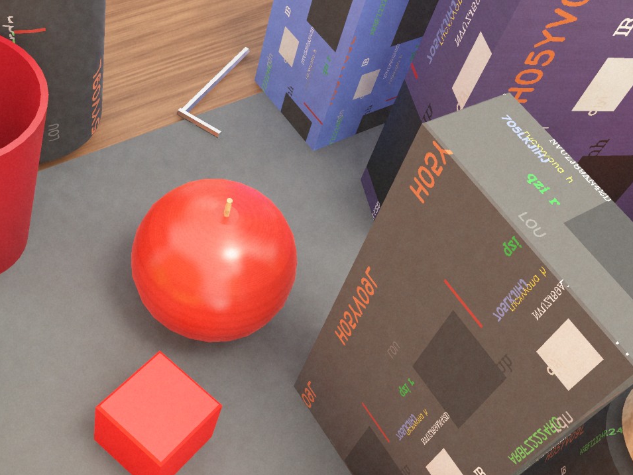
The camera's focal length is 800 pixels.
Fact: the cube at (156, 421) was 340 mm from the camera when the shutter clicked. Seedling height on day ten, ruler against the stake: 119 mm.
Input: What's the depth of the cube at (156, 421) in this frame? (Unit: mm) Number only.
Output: 340
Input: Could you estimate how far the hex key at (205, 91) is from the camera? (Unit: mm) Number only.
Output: 512
